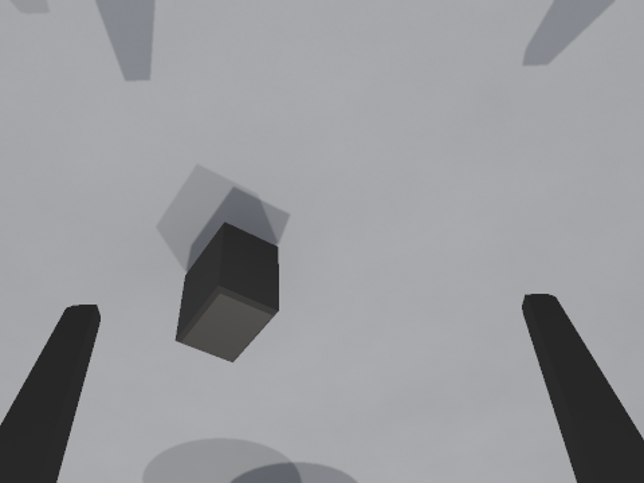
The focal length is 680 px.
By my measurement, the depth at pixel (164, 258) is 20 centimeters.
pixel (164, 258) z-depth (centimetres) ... 20
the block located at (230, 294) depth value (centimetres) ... 17
